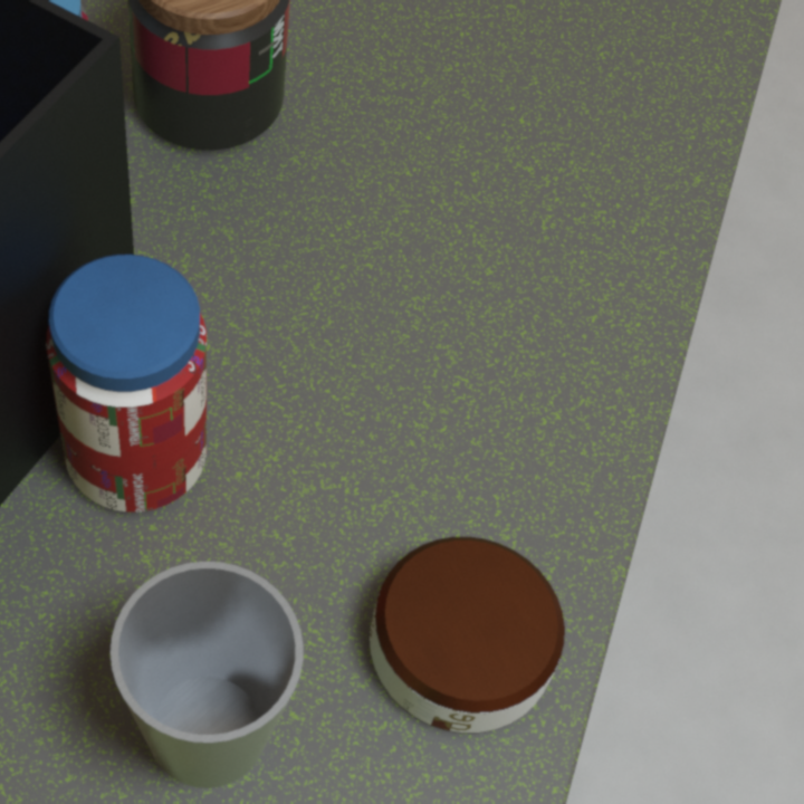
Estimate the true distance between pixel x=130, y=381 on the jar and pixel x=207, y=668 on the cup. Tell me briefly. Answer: Straight line: 142 millimetres.
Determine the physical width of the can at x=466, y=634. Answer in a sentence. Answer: It's about 83 millimetres across.
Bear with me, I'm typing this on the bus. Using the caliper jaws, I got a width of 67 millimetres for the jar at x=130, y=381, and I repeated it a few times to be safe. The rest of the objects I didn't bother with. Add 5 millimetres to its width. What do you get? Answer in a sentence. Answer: That comes to 72 millimetres.
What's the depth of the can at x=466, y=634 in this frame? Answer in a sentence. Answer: It's 671 millimetres away.
